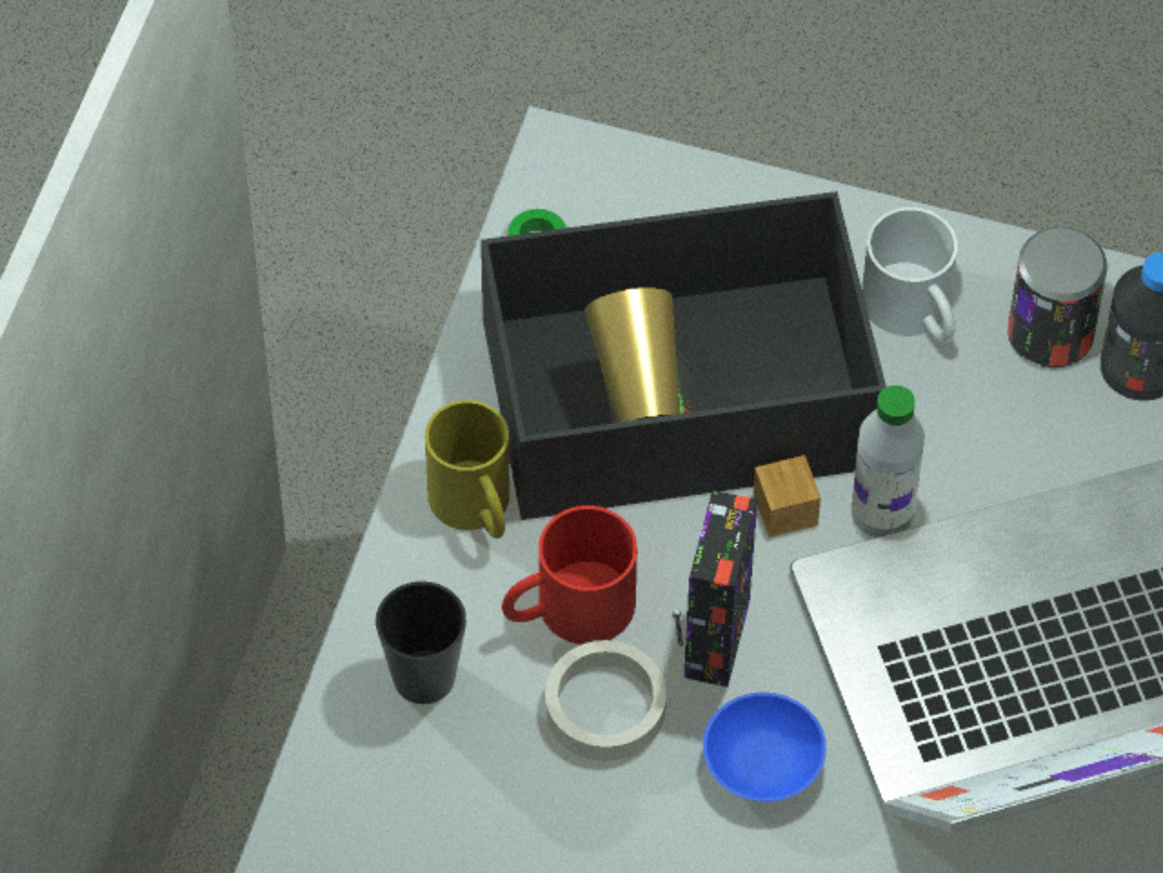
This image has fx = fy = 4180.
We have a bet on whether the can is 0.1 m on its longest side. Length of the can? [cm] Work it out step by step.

Depth ≈ 349.9 cm
Opposite edges: (1043, 367), (1069, 227)
Size in the image = √((1069 - 1043)² + (367 - 227)²) = 142 px
Actual size = depth · size in the image / focal length = 349.9 · 142 / 4180 = 11.9 cm
